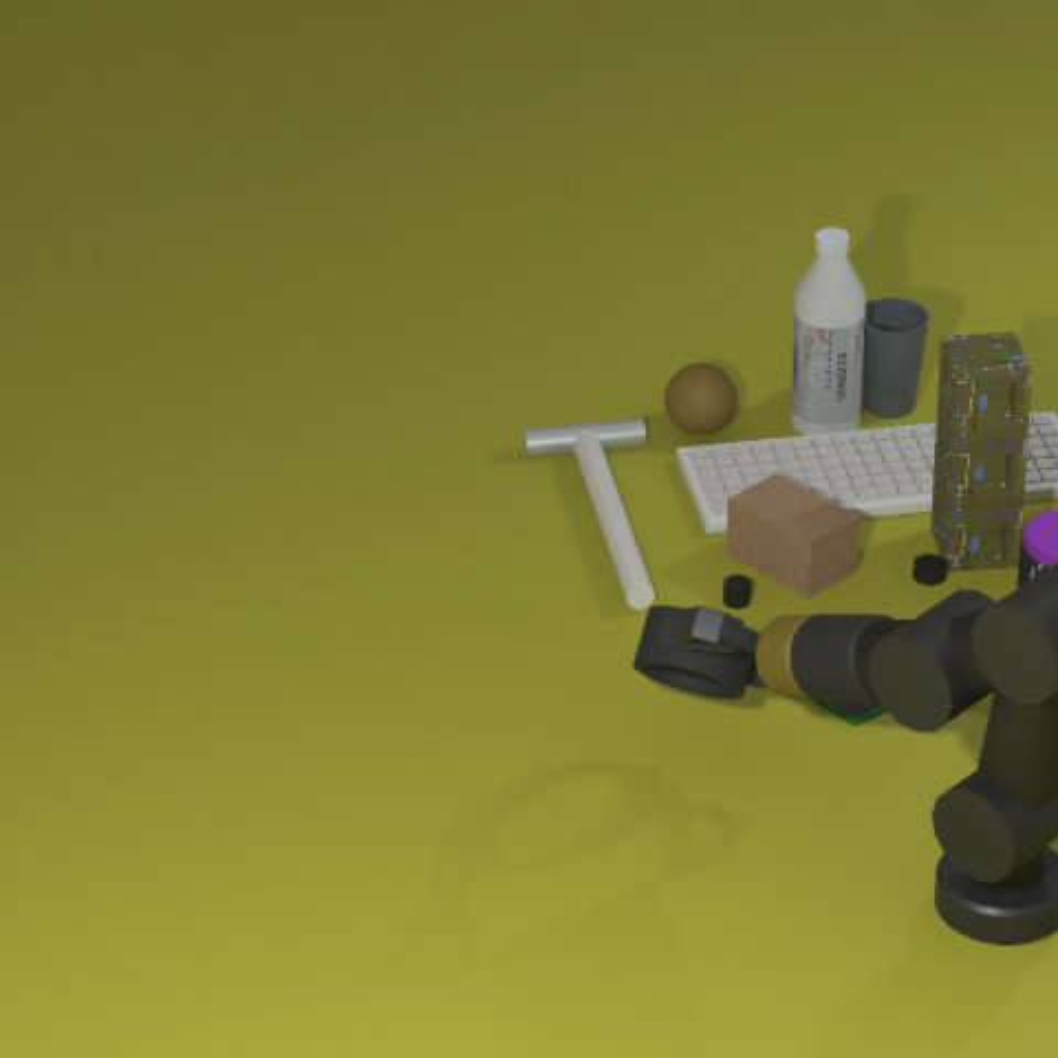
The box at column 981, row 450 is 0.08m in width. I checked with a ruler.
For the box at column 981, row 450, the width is 0.08m.
